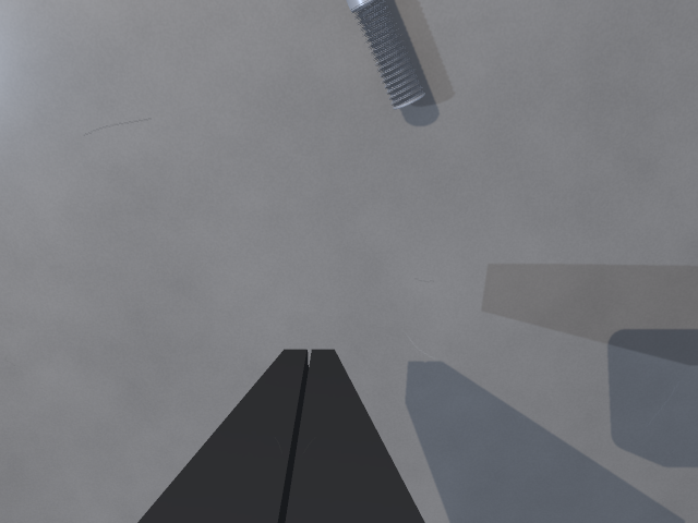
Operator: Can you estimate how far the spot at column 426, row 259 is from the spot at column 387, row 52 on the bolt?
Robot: Around 2.6 inches.
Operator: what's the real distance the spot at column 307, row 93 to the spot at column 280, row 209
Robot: Around 1.4 inches.
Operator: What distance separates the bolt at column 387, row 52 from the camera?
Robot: Around 5.7 inches.
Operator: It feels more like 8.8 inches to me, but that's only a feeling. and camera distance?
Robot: Around 5.7 inches.
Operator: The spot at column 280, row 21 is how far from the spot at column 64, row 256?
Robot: Around 4 inches.
